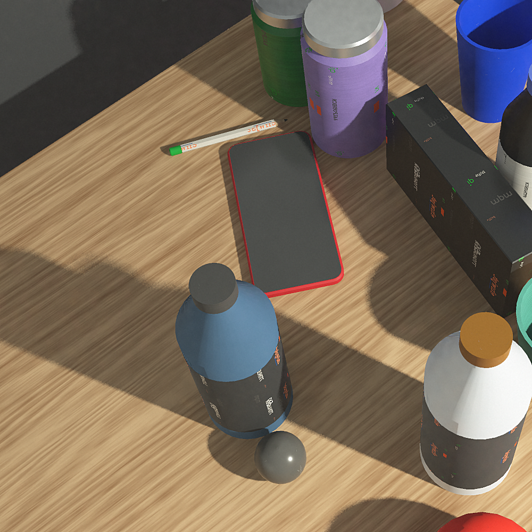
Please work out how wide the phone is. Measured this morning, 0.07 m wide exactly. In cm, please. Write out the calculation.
True size = 7.0 cm (your figure)
There's nothing to calculate: the width is 7.0 cm.
